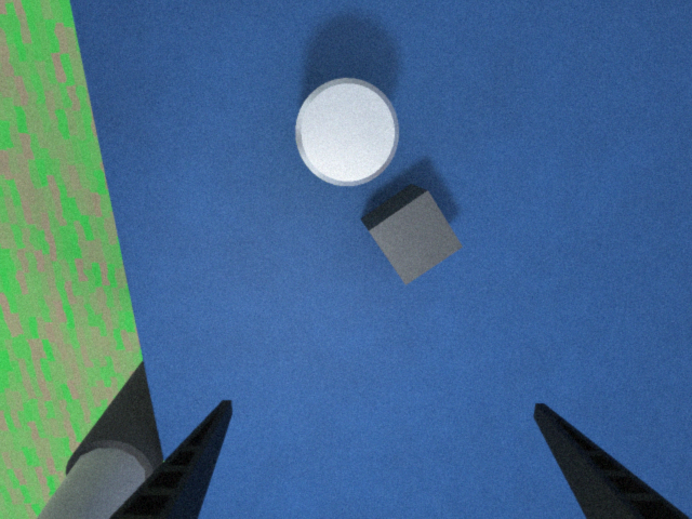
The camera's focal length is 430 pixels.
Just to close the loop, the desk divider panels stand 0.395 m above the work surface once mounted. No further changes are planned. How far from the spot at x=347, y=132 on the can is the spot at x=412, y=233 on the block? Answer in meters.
about 0.115 m
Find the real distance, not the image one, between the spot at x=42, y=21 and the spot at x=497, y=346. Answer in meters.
about 1.34 m
